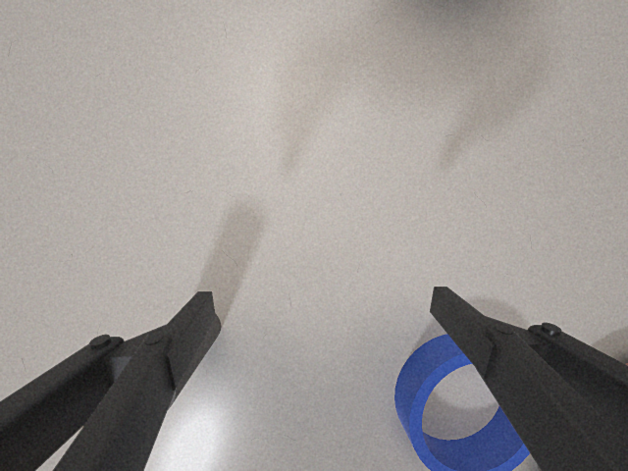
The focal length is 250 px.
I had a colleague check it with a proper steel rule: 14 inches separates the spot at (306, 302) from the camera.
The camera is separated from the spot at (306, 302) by 14 inches.
